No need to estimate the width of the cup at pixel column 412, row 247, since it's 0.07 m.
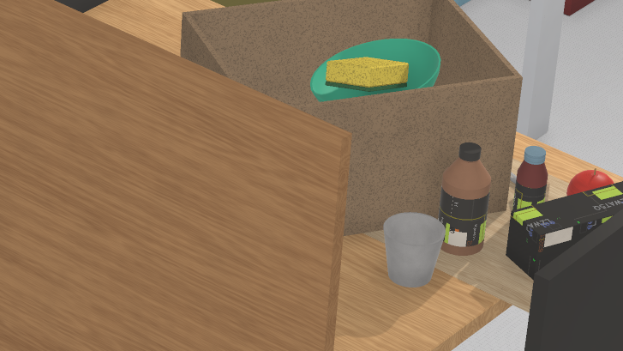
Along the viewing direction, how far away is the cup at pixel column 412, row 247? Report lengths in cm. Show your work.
True size = 7.0 cm (as stated)
Edge pixels: (386, 249), (440, 249)
Size in the image = 440 - 386 = 54 px
Focal length ≈ 2560 px
Distance from the camera = focal length · true size / size in the image = 2560 · 7.0 / 54 = 331.9 cm
